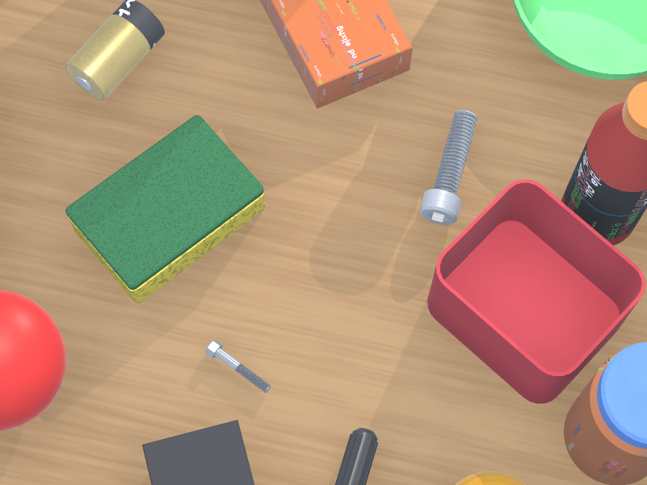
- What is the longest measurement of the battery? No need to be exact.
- 7 cm
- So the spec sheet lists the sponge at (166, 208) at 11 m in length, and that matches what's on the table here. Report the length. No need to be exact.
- 11 m can't be right. It looks like about 11 cm.
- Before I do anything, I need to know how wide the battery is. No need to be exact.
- 3 cm
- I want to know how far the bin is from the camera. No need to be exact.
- 85 cm
